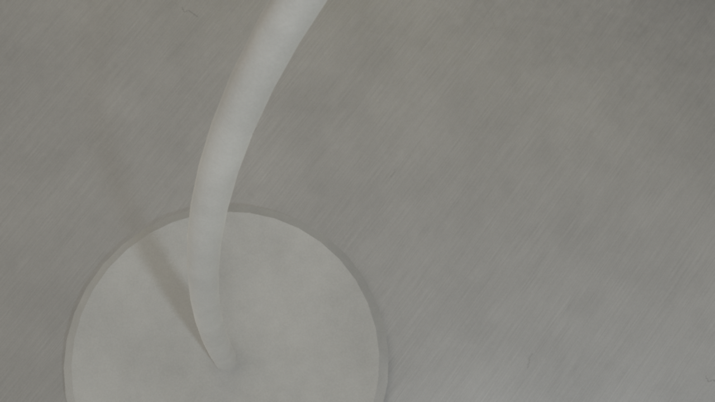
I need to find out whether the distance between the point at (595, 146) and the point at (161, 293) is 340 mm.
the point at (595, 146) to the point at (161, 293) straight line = 250 mm.
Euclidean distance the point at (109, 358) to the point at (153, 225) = 74 mm.
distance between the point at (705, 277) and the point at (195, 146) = 287 mm.
